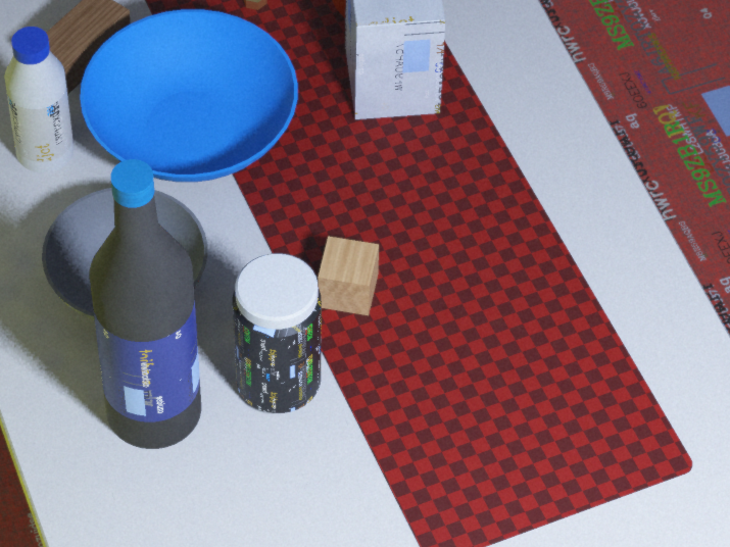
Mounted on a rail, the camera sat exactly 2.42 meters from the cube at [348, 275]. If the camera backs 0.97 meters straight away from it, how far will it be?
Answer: Going by the figure you gave, it's 3.39 meters.
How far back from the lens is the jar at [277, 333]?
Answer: 2.28 meters.
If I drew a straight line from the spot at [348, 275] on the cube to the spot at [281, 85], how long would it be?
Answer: I get 0.25 meters.
